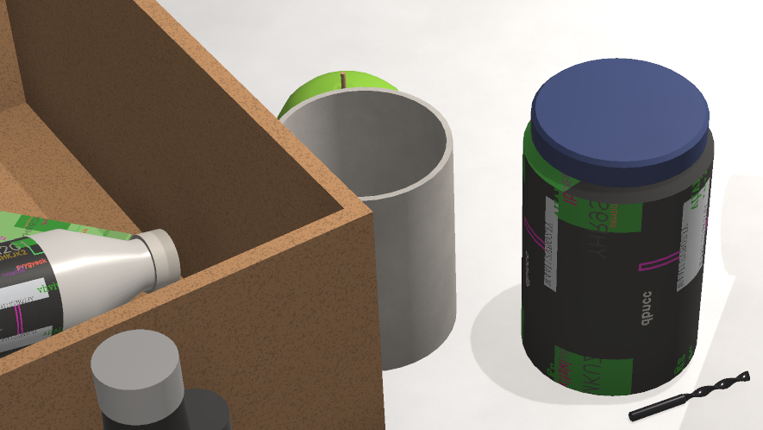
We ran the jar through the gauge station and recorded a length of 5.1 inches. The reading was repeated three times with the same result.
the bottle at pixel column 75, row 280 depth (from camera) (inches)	30
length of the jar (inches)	5.1
